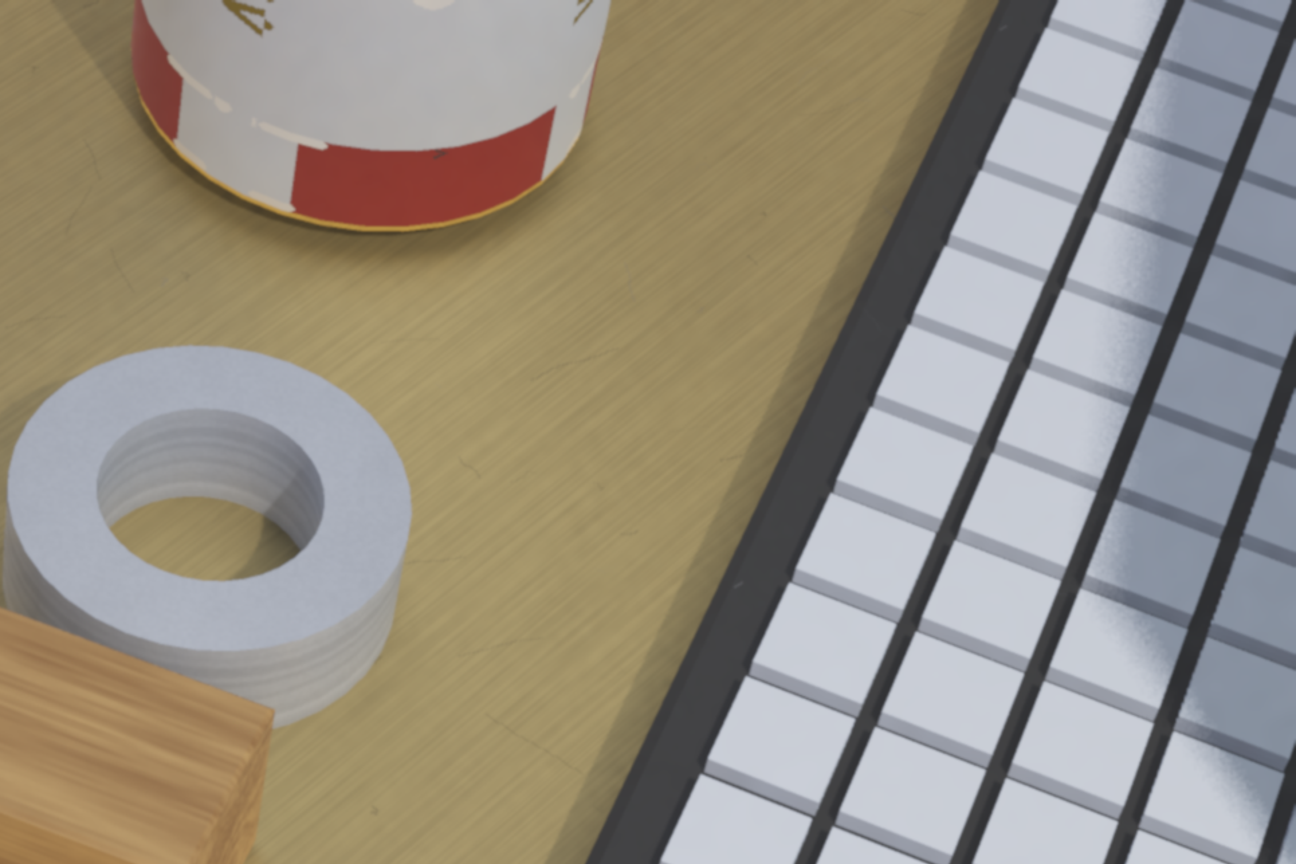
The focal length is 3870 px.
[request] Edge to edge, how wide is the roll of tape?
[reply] Approximately 5.7 centimeters
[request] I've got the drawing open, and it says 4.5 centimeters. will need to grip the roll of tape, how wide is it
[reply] 4.5 centimeters
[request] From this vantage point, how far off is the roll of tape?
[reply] Approximately 43.7 centimeters
